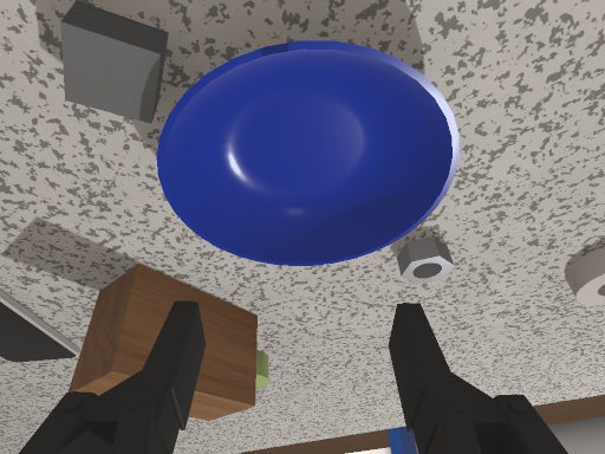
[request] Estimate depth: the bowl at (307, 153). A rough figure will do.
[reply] approx. 0.21 m
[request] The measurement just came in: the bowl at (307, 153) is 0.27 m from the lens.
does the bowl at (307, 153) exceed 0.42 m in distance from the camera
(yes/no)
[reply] no
